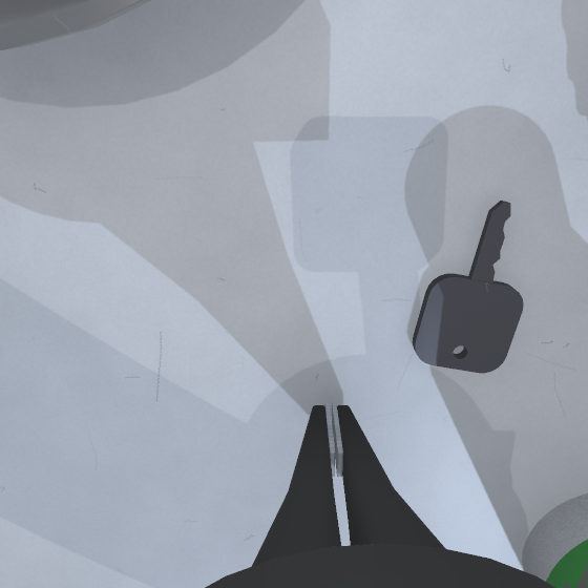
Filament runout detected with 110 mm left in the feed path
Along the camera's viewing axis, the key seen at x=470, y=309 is 142 mm out.
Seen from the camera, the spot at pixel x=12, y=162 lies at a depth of 131 mm.
